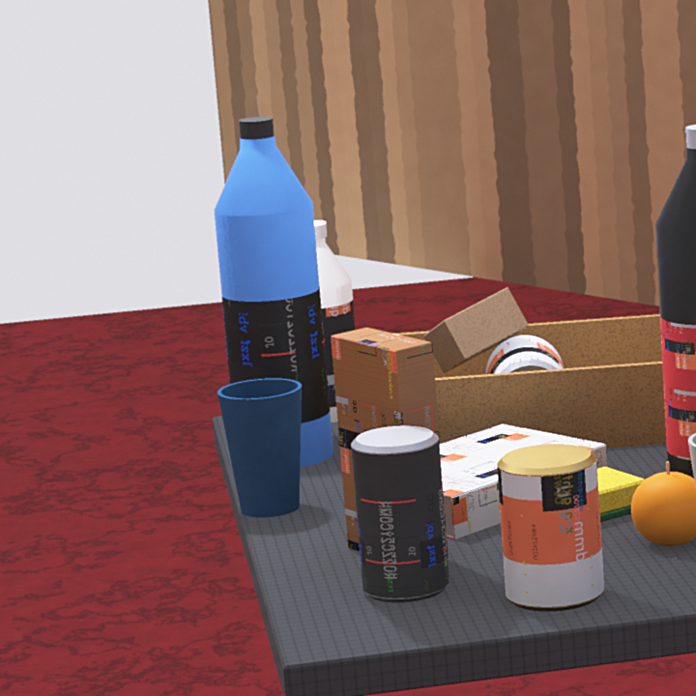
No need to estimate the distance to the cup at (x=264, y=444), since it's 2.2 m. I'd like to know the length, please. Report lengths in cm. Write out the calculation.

Depth = 220.0 cm (given)
Edge pixels: (259, 379), (259, 516)
Apparent size = 516 - 379 = 137 px
Focal length ≈ 2600 px
Physical size = depth · apparent size / focal length = 220.0 · 137 / 2600 = 11.6 cm
